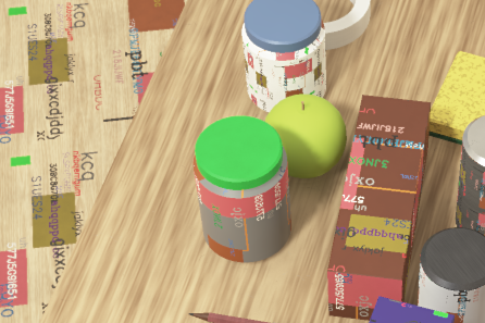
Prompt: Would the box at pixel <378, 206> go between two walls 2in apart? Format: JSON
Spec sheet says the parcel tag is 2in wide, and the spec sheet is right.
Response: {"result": false}

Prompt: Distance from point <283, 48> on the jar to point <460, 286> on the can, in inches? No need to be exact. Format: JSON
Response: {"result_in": 13}

